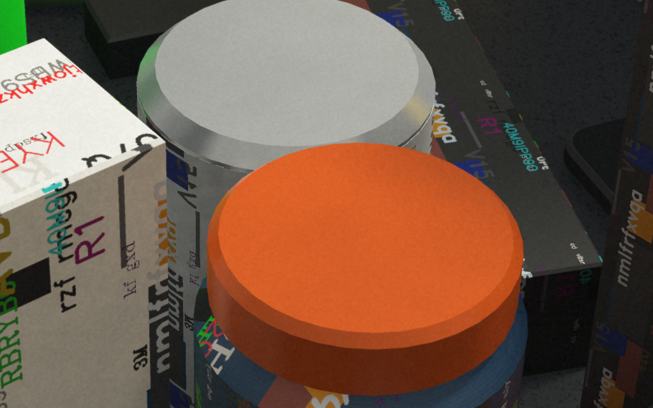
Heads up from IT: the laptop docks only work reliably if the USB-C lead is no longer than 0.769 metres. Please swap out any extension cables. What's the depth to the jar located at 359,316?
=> Around 0.36 metres
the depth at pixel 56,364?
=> Around 0.356 metres
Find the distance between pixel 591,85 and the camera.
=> Around 0.669 metres
